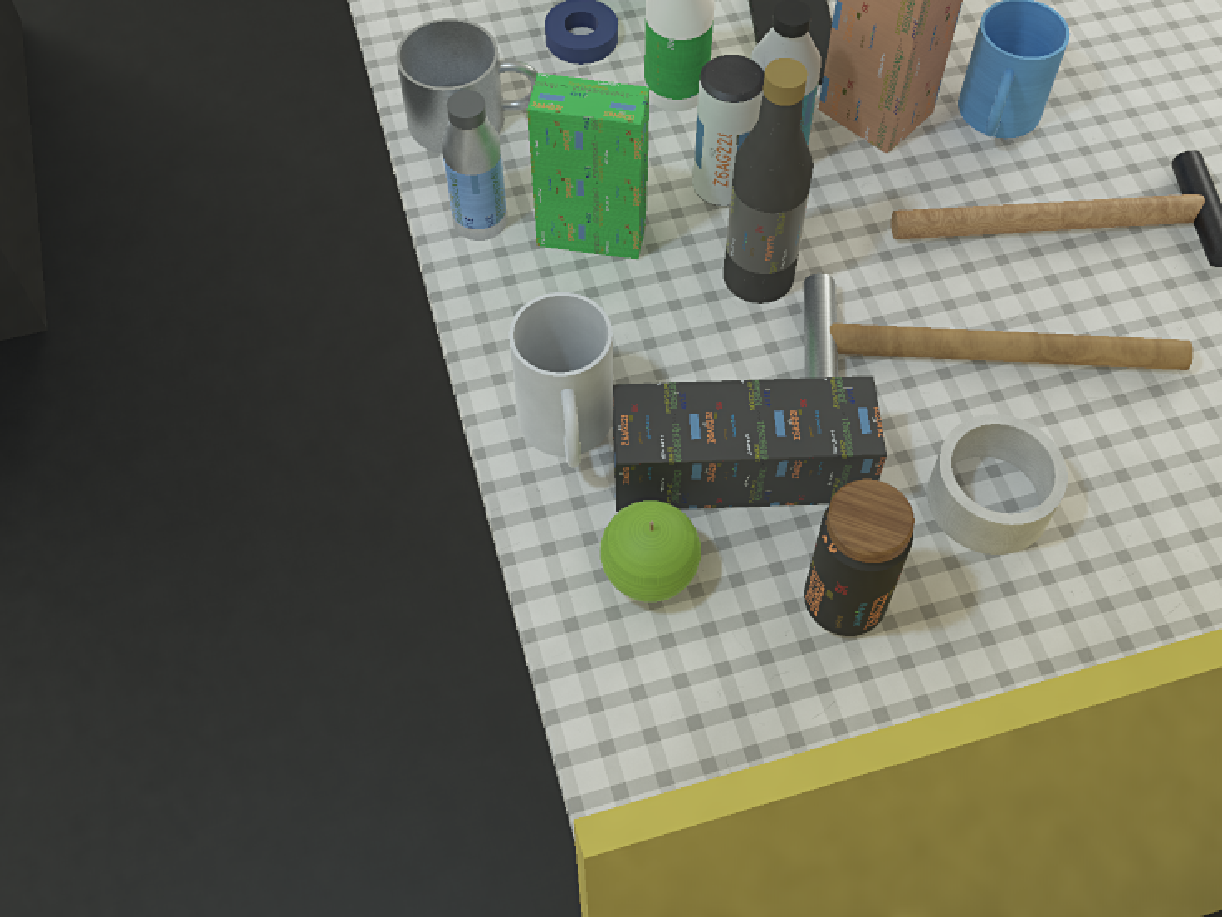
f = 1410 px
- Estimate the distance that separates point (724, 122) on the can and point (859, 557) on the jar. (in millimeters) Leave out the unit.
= 403
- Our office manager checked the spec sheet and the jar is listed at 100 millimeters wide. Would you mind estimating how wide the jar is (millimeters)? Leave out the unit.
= 100
